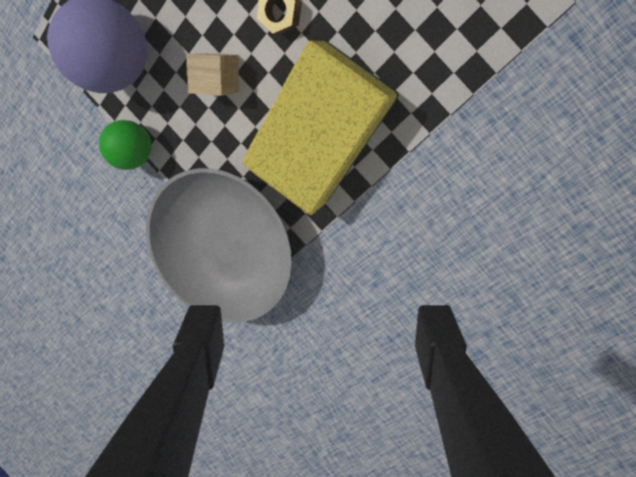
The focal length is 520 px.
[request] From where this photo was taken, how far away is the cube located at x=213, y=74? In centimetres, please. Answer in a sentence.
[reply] It's about 36.3 cm away.
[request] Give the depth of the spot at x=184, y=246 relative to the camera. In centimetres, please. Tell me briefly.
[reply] Somewhere near 44.5 cm.
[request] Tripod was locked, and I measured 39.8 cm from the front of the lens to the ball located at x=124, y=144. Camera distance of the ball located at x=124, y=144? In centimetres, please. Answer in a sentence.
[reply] It's 39.8 cm, as stated.
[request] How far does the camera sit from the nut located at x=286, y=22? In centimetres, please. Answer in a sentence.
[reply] It's 34.7 cm away.
